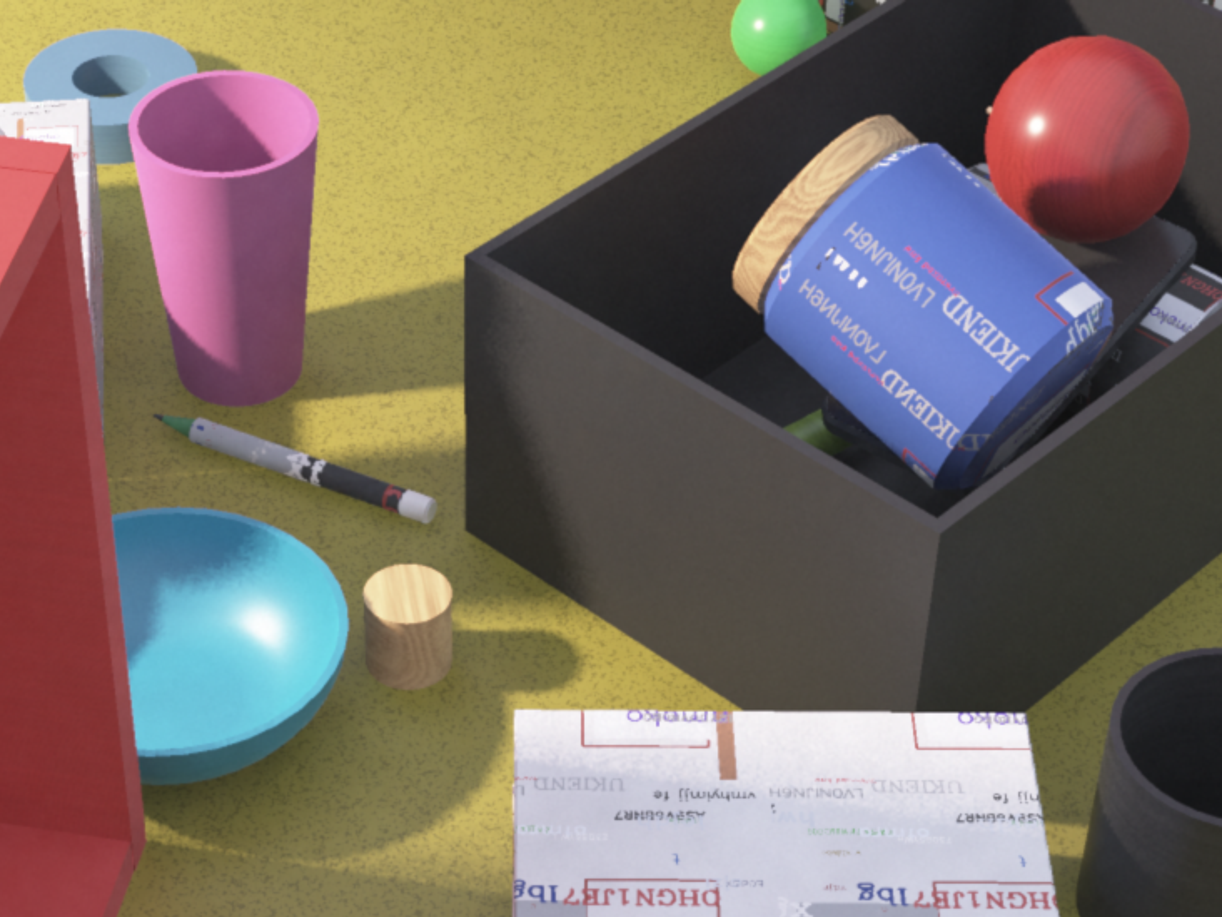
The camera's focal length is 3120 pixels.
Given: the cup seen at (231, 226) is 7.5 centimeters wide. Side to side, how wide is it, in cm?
7.5 cm.
